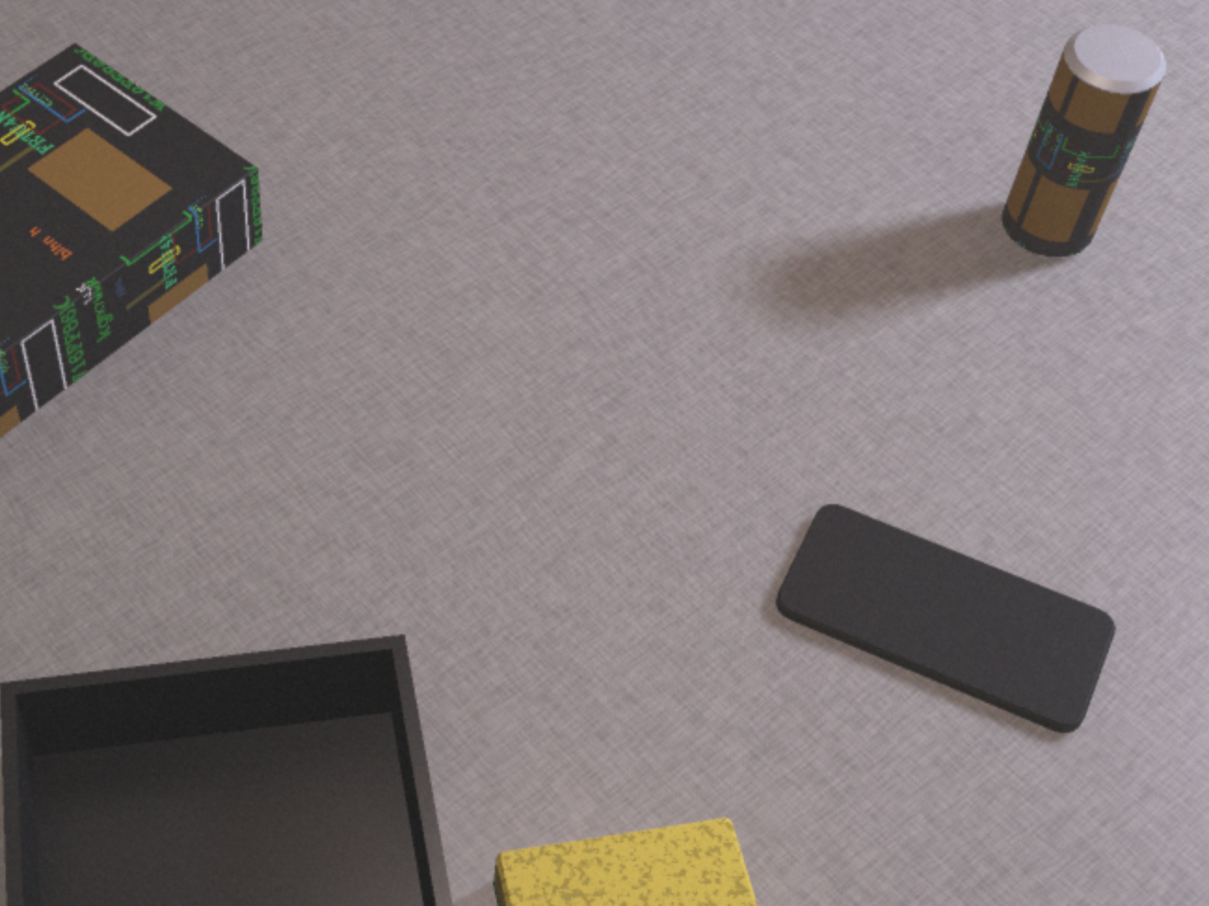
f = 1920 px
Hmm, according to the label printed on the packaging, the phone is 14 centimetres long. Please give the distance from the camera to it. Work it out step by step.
True size = 14.0 cm (given)
Edge pixels: (797, 556), (1098, 678)
Size in the image = sqrt((1098 - 797)**2 + (678 - 556)**2) = 325 px
Distance from the camera = focal length * true size / size in the image = 1920 * 14.0 / 325 = 82.7 cm
